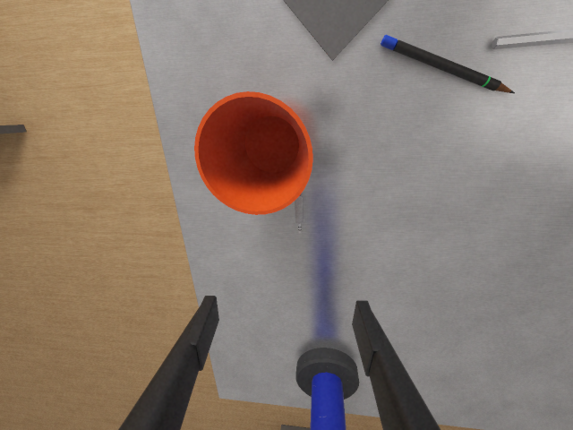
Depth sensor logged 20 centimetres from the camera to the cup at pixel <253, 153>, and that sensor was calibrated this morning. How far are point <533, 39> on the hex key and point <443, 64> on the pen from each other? 5 centimetres.
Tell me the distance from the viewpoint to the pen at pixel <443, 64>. 15.9 centimetres.
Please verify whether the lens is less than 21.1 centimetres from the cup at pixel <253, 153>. Yes.
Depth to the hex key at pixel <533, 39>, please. 14.9 centimetres.
